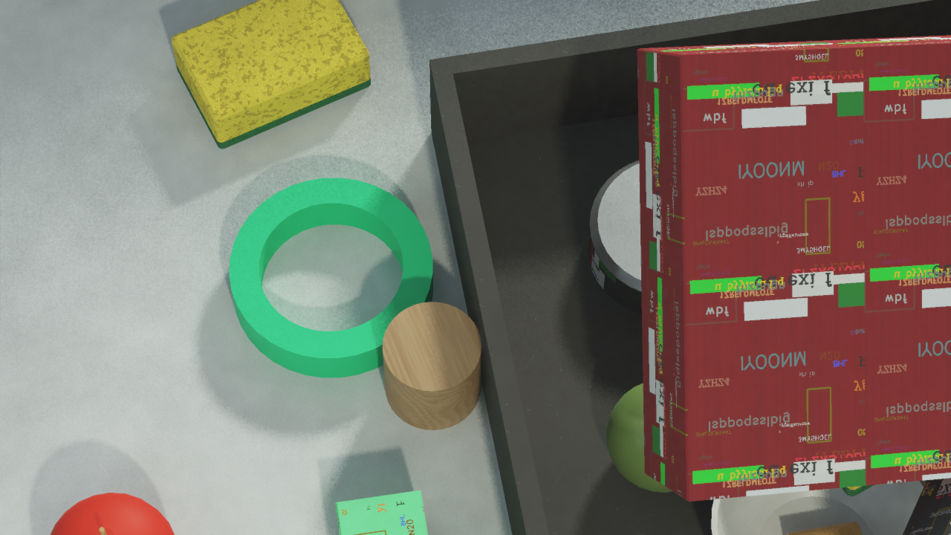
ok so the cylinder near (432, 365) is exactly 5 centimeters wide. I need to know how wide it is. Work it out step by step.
Actual size = 5.0 cm (as stated)
No estimate is needed, so the answer is 5.0 cm.
